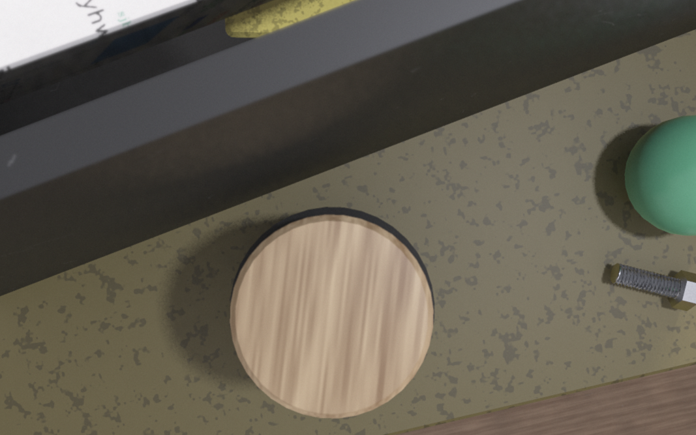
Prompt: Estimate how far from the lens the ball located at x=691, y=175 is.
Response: 0.288 m.

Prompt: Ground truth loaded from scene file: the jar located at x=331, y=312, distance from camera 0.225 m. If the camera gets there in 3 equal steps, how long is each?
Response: 0.075 m.

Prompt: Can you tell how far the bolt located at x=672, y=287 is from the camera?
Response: 0.326 m.

